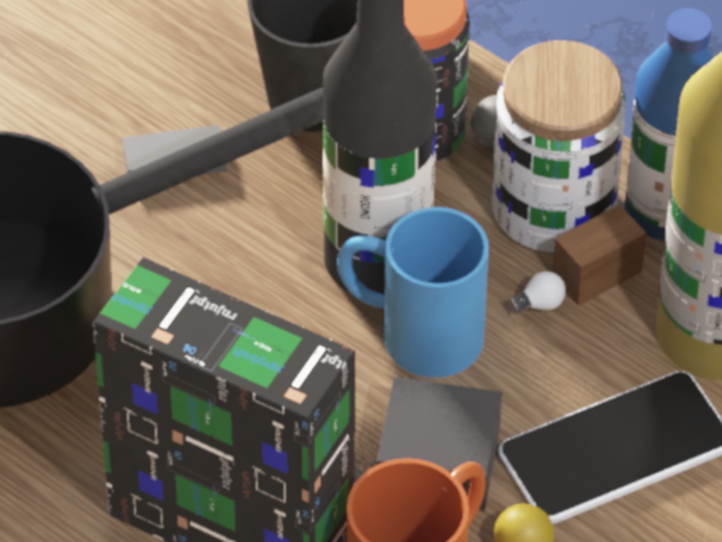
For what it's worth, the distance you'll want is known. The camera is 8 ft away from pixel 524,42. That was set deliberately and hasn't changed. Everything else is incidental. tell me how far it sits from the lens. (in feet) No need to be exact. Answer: 8 ft.
